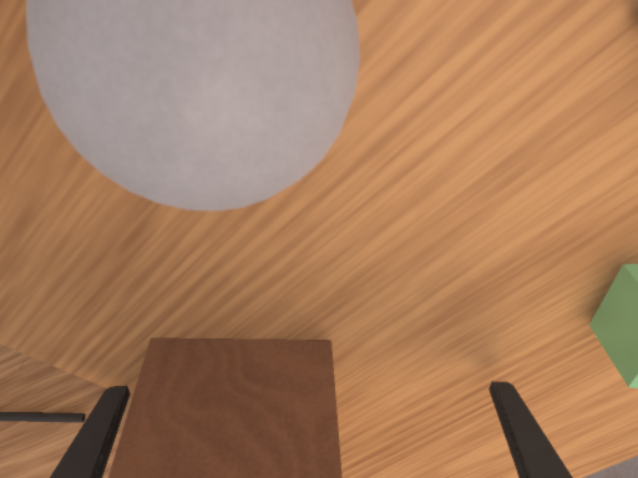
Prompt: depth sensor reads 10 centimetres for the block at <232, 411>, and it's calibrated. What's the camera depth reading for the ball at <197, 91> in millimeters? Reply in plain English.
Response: 41 mm.

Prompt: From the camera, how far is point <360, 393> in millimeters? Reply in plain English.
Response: 133 mm from the camera.

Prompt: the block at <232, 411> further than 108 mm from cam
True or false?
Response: False

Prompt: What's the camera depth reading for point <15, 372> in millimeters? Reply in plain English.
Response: Depth: 124 mm.

